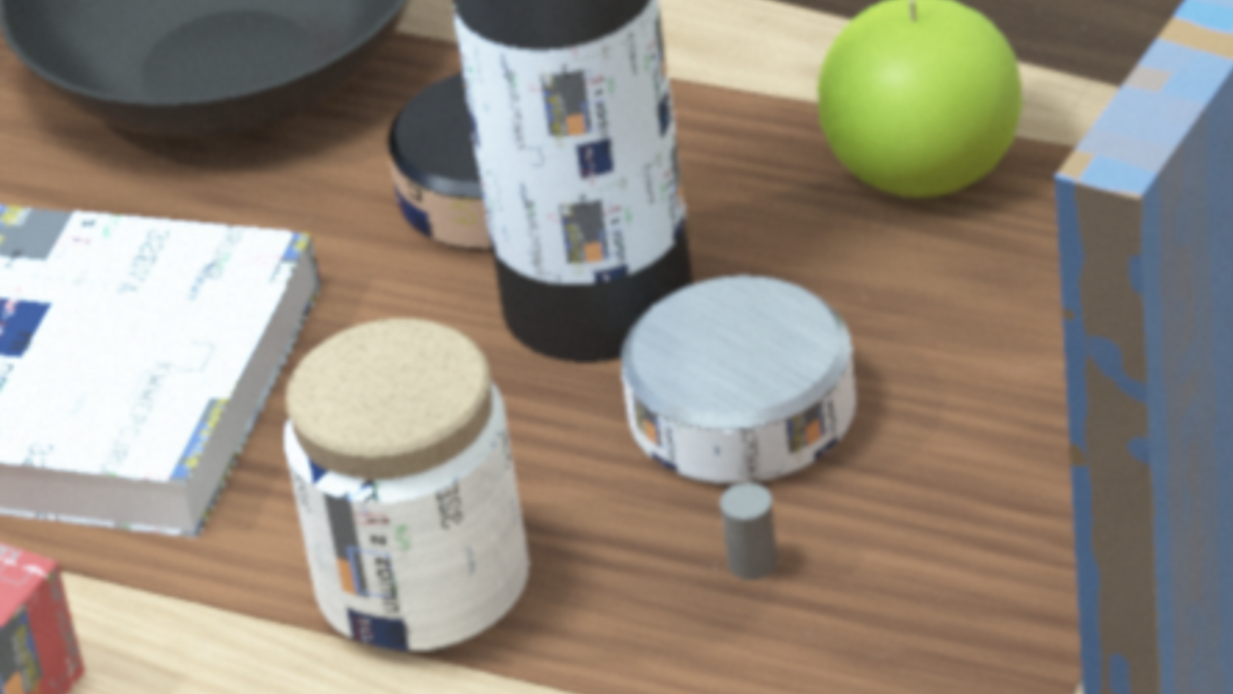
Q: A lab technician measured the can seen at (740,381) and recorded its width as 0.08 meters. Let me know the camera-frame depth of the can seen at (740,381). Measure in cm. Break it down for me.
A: Real size = 8.0 cm (your figure)
Edge pixels: (625, 393), (851, 368)
Apparent size = √((851 − 625)² + (393 − 368)²) = 227 px
Focal length ≈ 4030 px
Distance = focal length × real size / apparent size = 4030 × 8.0 / 227 = 142.0 cm
